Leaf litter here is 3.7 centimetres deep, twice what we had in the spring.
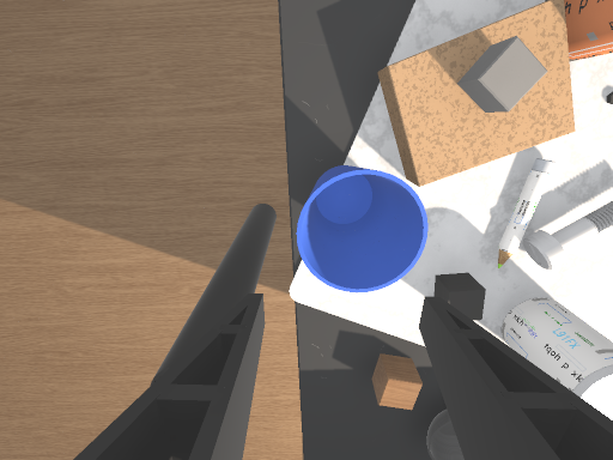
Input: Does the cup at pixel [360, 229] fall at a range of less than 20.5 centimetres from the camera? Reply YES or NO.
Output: NO
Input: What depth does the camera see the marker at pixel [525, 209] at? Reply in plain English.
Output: The distance between the lens and the marker at pixel [525, 209] is 31 centimetres.
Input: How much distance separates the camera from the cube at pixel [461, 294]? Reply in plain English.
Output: The z-distance from the camera to the cube at pixel [461, 294] is 31.8 centimetres.
